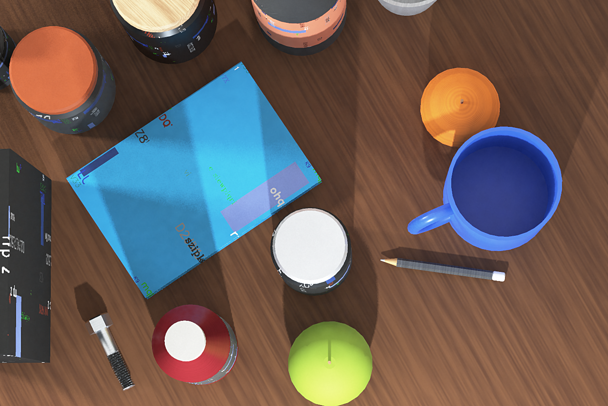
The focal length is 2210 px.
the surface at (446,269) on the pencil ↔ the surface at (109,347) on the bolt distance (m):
0.28
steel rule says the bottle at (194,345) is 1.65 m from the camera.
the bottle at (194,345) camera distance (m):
1.65
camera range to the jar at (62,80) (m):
1.73
